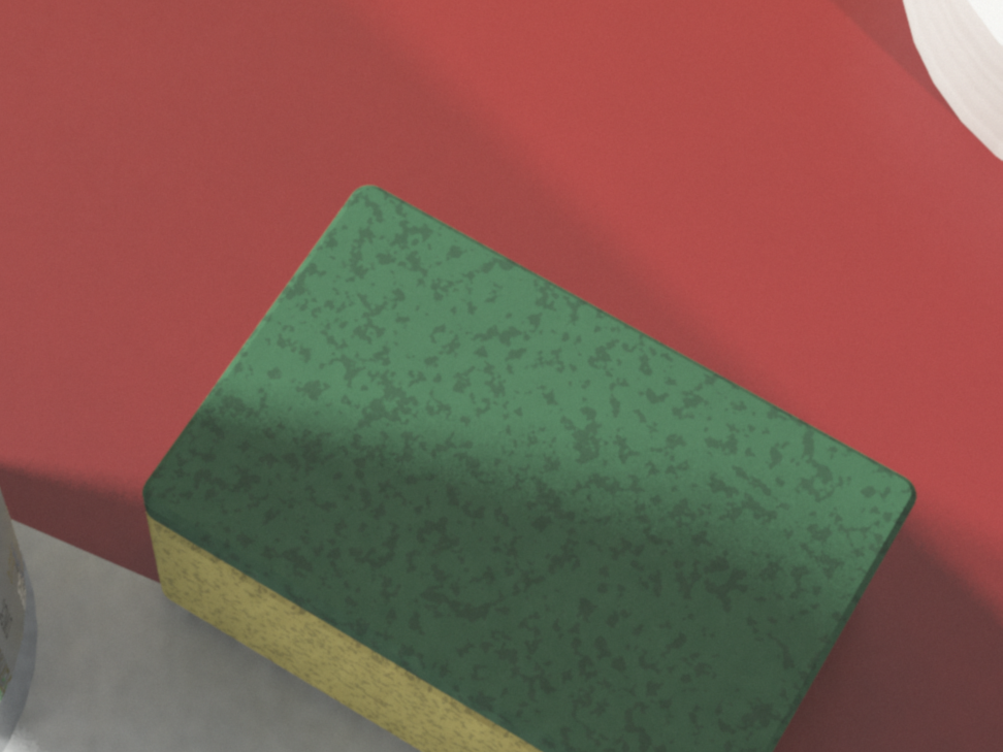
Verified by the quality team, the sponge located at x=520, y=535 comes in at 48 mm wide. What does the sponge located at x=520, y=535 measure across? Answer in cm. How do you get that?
True size ≈ 4.8 cm (from the question)
There's nothing to calculate: the width is 4.8 cm.
